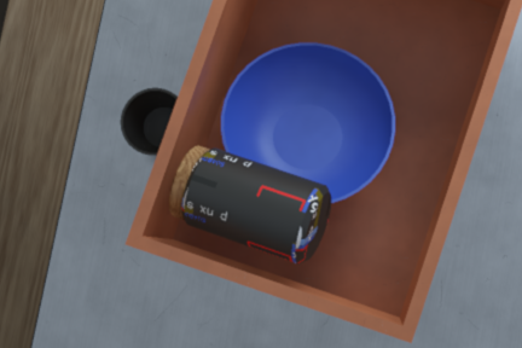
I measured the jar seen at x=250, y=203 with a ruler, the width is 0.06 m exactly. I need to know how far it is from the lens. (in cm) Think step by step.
Physical size = 6.0 cm (given)
Endpoints: (236, 242), (262, 165)
Size in pixels = √((262 - 236)² + (242 - 165)²) = 81 px
Focal length ≈ 1430 px
Depth = focal length · physical size / size in pixels = 1430 · 6.0 / 81 = 105.9 cm
